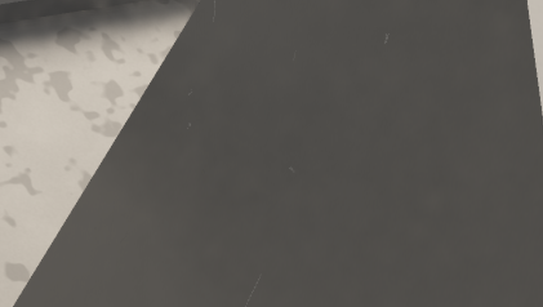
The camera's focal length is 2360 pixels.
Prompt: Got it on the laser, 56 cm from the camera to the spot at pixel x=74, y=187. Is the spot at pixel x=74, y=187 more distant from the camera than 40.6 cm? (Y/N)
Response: Y

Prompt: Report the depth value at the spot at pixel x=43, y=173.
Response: 55.9 cm

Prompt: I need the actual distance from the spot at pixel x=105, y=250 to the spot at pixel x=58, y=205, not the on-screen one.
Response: 9.5 cm

